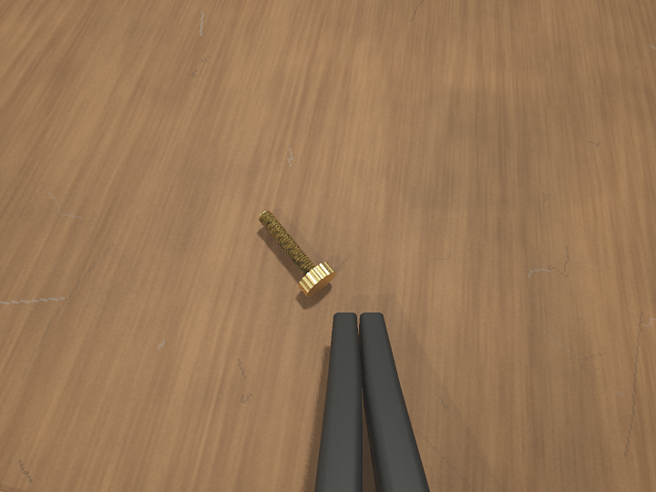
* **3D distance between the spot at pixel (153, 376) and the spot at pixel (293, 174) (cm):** 8.2
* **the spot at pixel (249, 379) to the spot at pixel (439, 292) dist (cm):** 6.8
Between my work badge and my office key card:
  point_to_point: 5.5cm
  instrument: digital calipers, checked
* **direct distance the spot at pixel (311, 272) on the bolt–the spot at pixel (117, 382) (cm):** 6.3
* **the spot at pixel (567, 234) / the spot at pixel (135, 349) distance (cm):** 15.4
